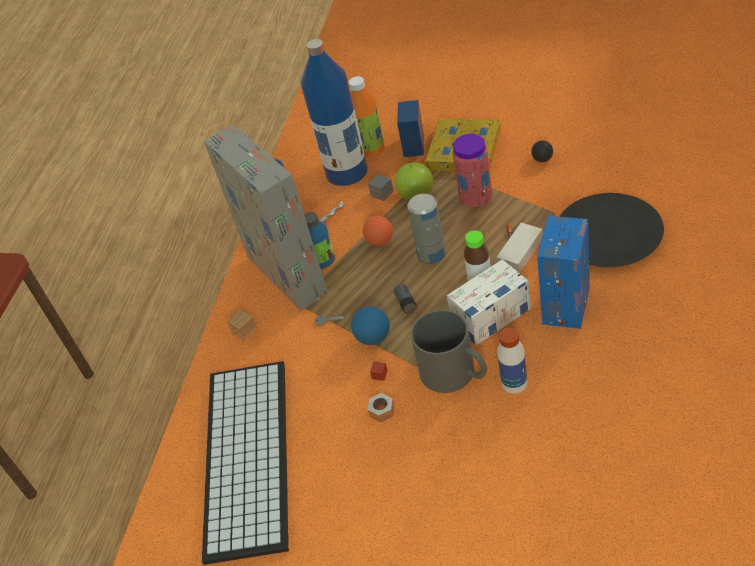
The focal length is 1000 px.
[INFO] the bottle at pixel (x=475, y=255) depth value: 1.71 metres
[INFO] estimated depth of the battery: 1.76 metres
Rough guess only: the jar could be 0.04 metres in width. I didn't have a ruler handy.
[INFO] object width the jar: 0.06 metres
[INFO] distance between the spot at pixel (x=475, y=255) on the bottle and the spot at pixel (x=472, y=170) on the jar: 0.21 metres
